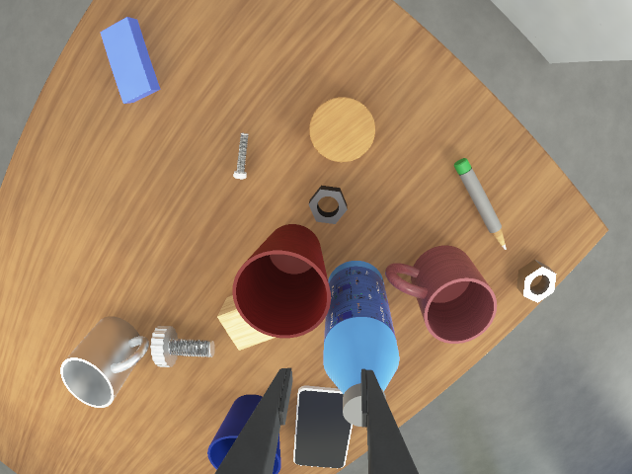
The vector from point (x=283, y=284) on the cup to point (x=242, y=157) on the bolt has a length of 5 inches.
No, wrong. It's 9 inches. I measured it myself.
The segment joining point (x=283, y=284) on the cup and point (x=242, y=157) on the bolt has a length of 9 inches.
